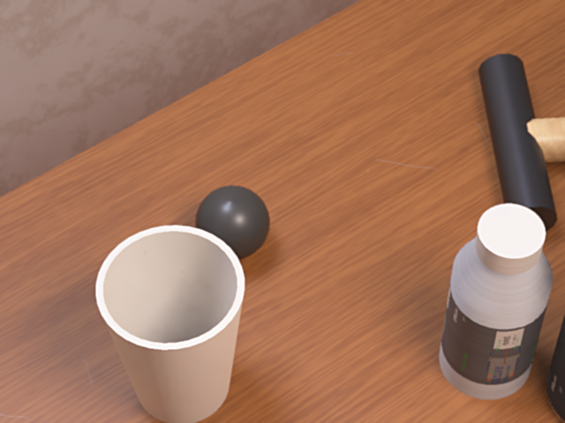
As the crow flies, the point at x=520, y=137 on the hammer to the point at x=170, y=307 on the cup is 9 inches.
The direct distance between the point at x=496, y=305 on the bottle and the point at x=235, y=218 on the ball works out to 6 inches.
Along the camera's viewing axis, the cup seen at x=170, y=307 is 28 inches out.
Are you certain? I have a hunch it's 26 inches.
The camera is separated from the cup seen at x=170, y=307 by 28 inches.
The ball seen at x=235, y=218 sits 29 inches from the camera.
